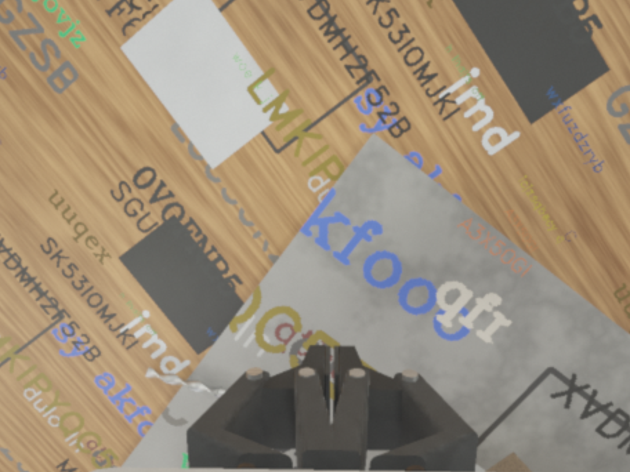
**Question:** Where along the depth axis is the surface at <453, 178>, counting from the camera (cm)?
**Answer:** 17 centimetres.

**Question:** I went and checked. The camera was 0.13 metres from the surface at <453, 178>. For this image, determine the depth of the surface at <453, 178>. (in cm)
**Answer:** 13 centimetres.

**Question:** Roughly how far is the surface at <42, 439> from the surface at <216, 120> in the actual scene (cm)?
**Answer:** 13.9 centimetres.

